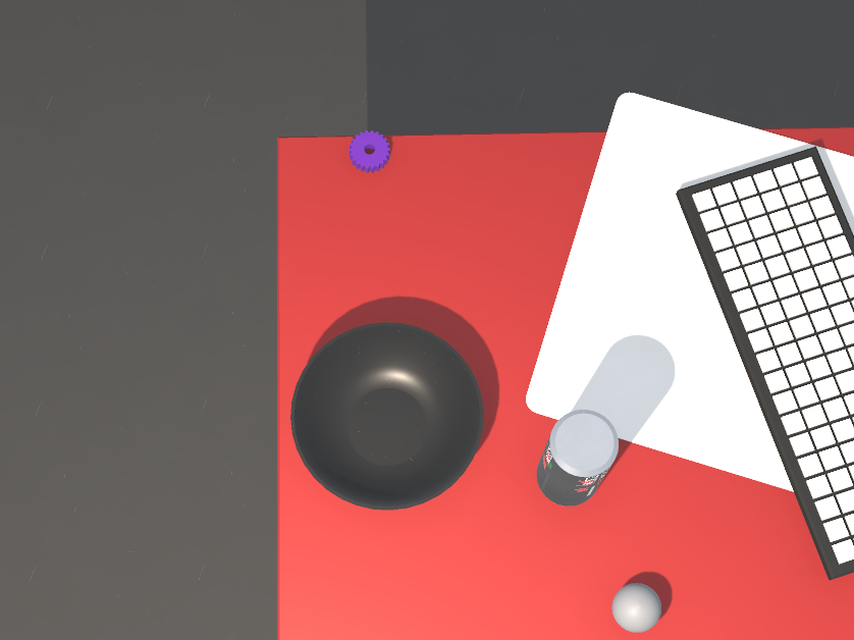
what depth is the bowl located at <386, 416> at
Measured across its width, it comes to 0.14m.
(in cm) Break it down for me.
Actual span ≈ 14.0 cm, as given
Opposite edges: (320, 483), (454, 349)
Span in the image = sqrt((454 - 320)^2 + (483 - 349)^2) = 190 px
Focal length ≈ 1680 px
Distance = focal length * actual span / span in the image = 1680 * 14.0 / 190 = 123.8 cm
